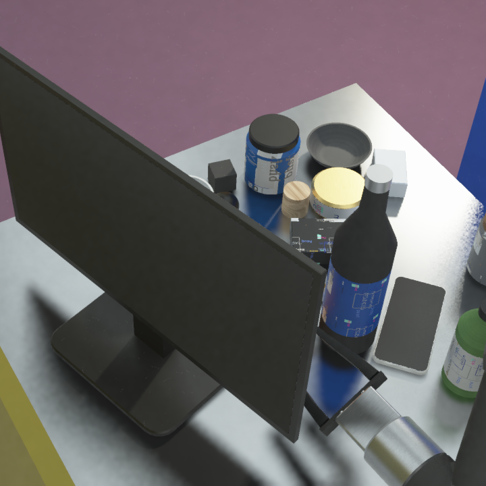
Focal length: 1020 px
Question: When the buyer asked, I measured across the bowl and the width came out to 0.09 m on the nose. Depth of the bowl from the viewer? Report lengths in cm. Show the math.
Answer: Real span ≈ 9.0 cm (your figure)
Endpoints: (306, 143), (372, 147)
Span in the image = √((372 - 306)² + (147 - 143)²) = 66 px
Distance from the camera = focal length × real span / span in the image = 1020 × 9.0 / 66 = 139.1 cm
